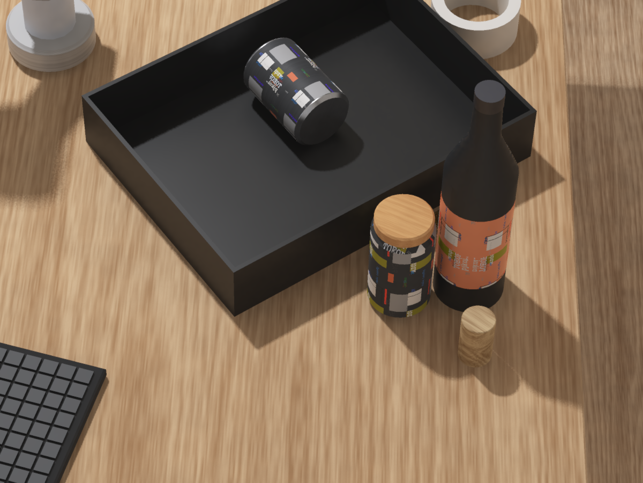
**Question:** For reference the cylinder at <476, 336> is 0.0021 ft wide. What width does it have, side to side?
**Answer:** About 0.1 ft, going by the photo. Is 0.0021 ft a typo?

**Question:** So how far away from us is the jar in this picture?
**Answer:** About 7.3 ft.

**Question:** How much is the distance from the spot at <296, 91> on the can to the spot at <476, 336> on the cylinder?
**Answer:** About 1.2 ft.

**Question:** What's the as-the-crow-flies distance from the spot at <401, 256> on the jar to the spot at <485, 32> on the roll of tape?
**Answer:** About 1.3 ft.

